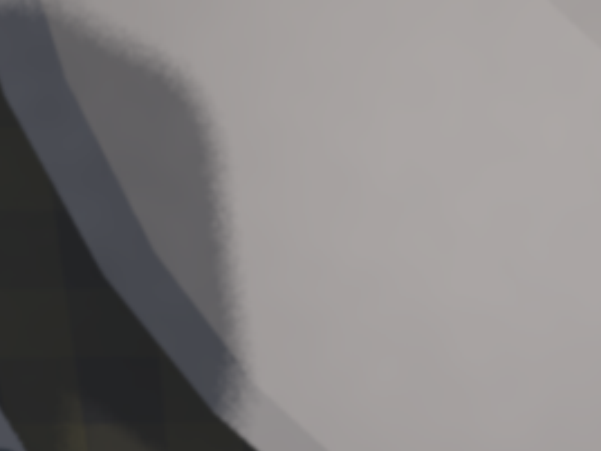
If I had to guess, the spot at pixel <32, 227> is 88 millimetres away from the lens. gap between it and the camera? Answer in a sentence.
Relative to the camera, the spot at pixel <32, 227> sits at a depth of 97 millimetres.

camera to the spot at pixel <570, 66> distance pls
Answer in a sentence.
The camera is separated from the spot at pixel <570, 66> by 84 millimetres.

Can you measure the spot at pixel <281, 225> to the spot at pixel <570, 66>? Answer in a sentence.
As the crow flies, the spot at pixel <281, 225> to the spot at pixel <570, 66> is 34 millimetres.

